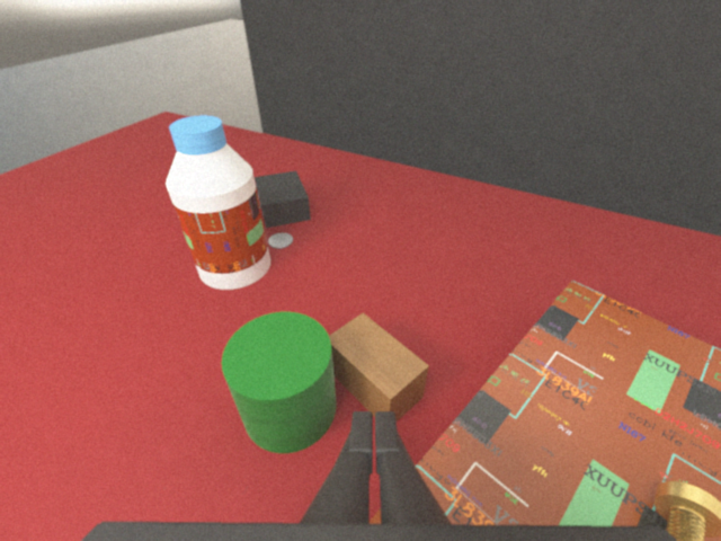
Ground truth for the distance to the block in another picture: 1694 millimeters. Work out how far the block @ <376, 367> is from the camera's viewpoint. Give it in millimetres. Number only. 199
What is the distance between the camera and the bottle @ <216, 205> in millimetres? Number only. 243
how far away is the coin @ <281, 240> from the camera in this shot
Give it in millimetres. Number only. 330
